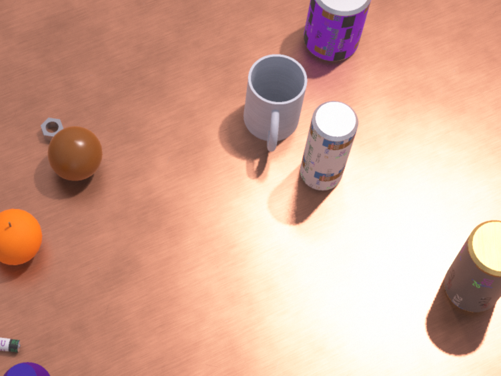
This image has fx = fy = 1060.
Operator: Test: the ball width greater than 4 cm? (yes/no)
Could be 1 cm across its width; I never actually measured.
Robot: Yes.
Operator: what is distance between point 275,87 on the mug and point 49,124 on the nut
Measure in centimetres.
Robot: Approx. 29 cm.
